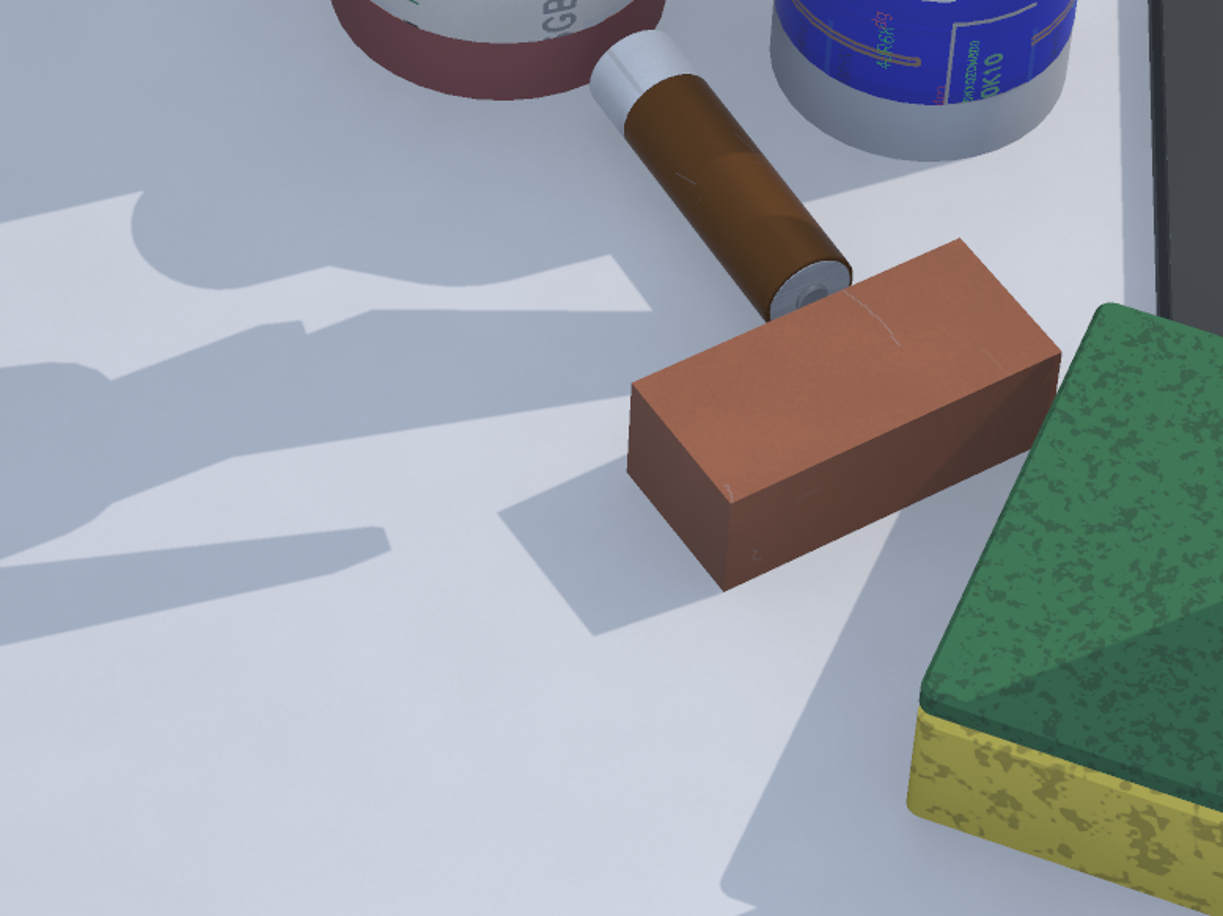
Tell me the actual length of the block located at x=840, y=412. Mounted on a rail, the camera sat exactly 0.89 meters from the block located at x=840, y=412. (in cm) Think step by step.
Distance: about 89.0 cm (your figure)
Endpoints: (649, 500), (1033, 321)
Size in pixels = sqrt((1033 - 649)^2 + (500 - 321)^2) = 424 px
Focal length: about 5110 px
Actual size = distance * size in pixels / focal length = 89.0 * 424 / 5110 = 7.4 cm
